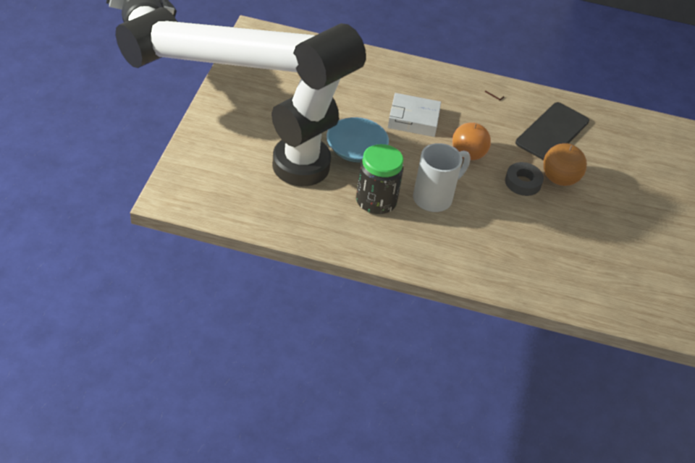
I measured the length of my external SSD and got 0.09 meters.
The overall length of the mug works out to 0.12 meters.
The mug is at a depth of 1.68 meters.
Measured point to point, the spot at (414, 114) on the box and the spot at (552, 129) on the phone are 0.26 meters apart.
